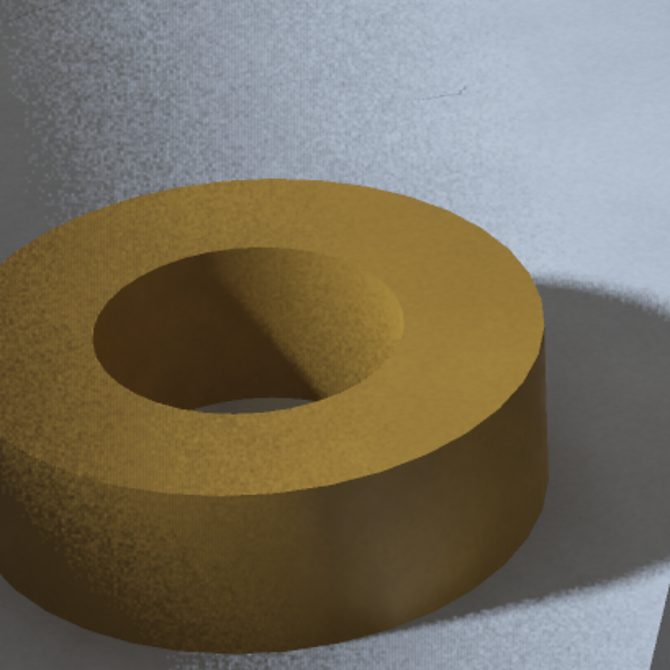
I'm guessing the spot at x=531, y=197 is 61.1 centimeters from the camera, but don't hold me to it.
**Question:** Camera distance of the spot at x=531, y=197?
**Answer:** ~49.4 centimeters

